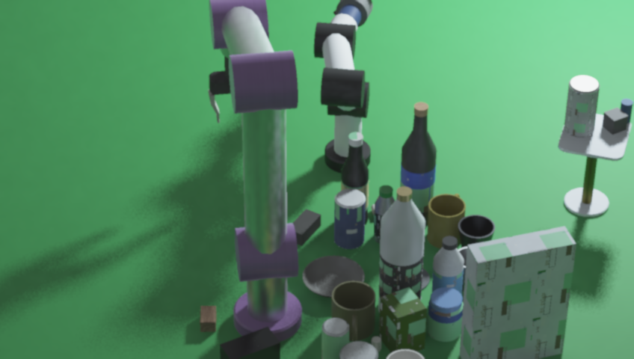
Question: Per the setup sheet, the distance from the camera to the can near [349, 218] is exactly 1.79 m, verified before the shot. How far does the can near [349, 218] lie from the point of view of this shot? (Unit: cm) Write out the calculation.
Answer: Distance from the camera = 179.0 cm (from the question)
No estimate is needed, so the answer is 179.0 cm.
